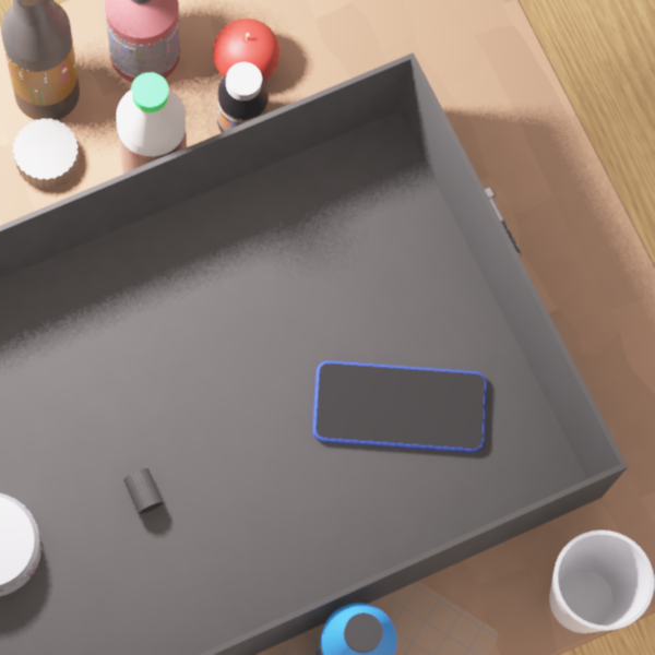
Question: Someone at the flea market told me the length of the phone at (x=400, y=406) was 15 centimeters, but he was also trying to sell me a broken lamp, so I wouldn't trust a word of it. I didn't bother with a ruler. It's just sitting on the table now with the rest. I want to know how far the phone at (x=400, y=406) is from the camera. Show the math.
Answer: Actual span ≈ 14.9 cm
Edges: (314, 400), (485, 413)
Span in the image = √((485 − 314)² + (413 − 400)²) = 171 px
Focal length ≈ 2130 px
Distance from the camera = focal length × actual span / span in the image = 2130 × 14.9 / 171 = 185.6 cm
